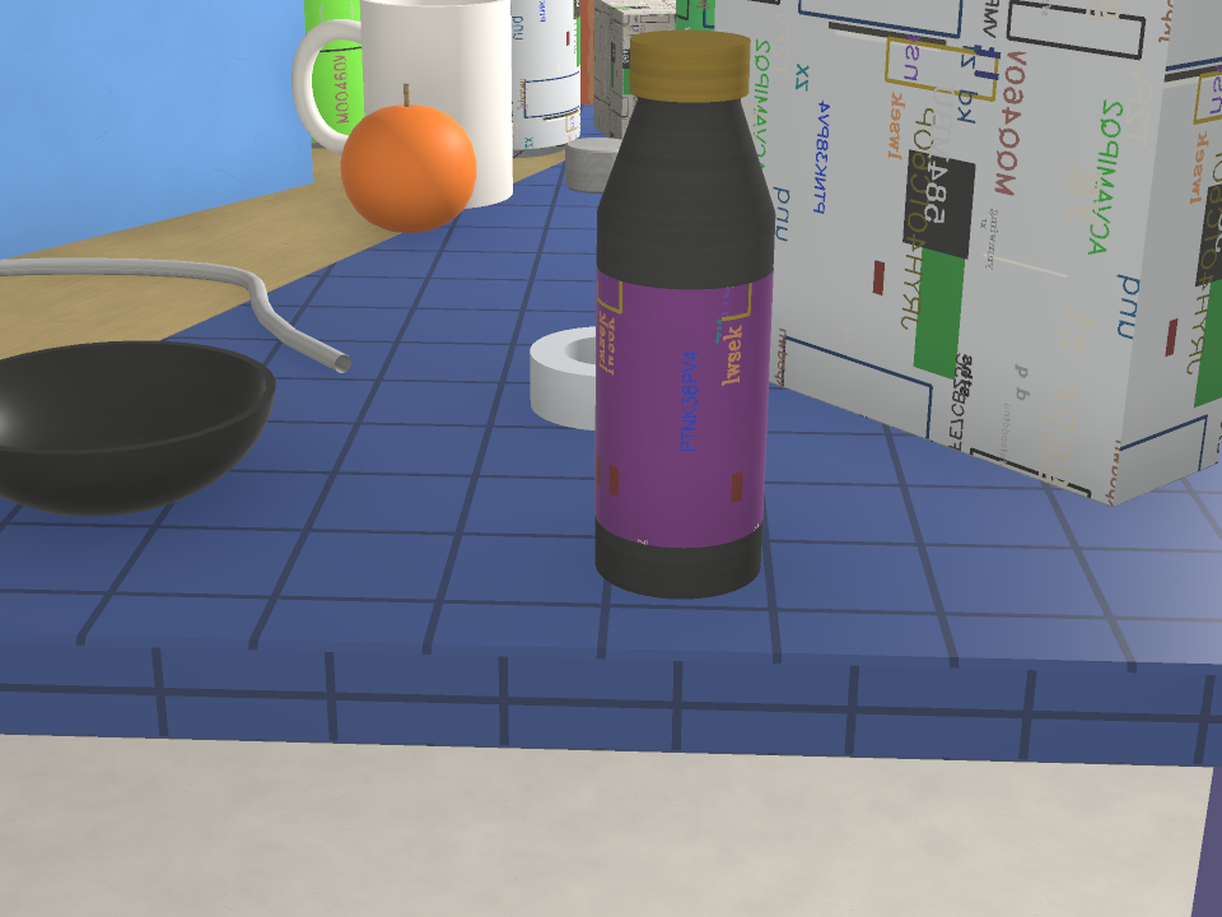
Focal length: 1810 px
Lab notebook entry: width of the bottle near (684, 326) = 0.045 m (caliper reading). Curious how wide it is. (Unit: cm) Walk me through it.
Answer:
Real size: about 4.5 cm (given)
Answer: 4.5 cm
